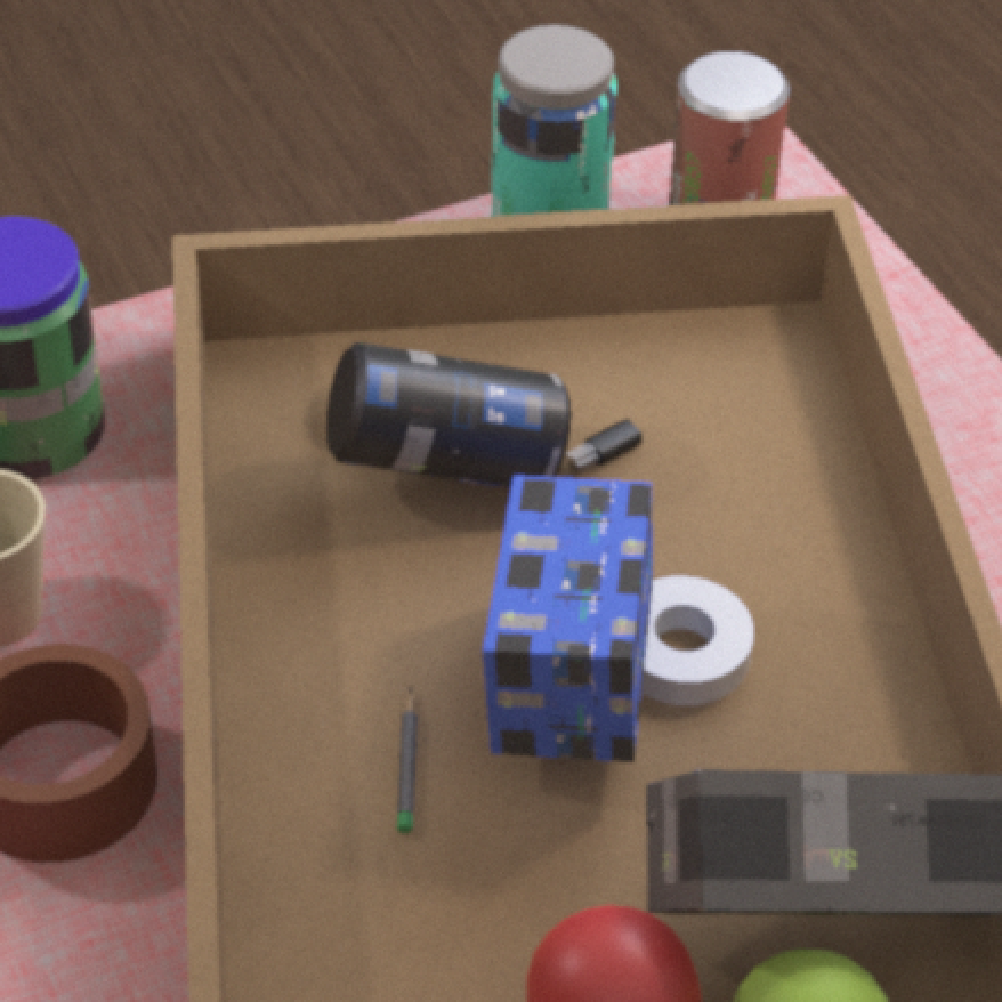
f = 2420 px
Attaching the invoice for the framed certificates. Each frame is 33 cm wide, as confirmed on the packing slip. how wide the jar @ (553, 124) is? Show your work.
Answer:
Distance from the camera ≈ 142.4 cm
Edge pixels: (493, 120), (611, 122)
Size in pixels = √((611 - 493)² + (122 - 120)²) = 118 px
Physical size = distance from the camera × size in pixels / focal length = 142.4 × 118 / 2420 = 6.9 cm
